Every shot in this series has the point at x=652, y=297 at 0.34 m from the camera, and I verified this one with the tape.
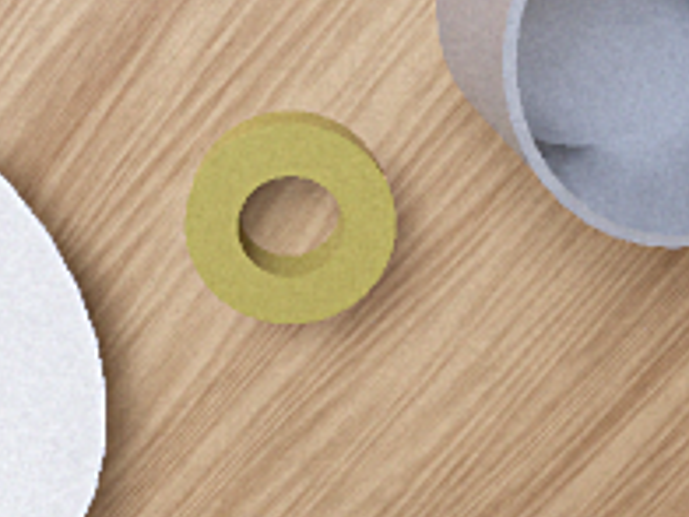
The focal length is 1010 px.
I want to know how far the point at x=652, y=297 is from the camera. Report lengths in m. That's given as 0.34 m.
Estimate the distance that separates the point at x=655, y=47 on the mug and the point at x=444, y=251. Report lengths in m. 0.095 m
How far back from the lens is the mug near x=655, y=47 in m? 0.305 m from the camera.
